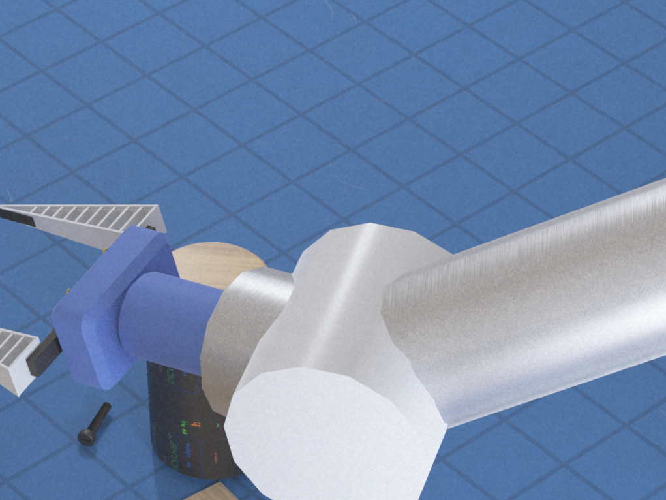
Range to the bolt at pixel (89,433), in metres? 1.91 m
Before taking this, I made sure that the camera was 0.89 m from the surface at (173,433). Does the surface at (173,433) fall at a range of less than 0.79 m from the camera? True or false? False
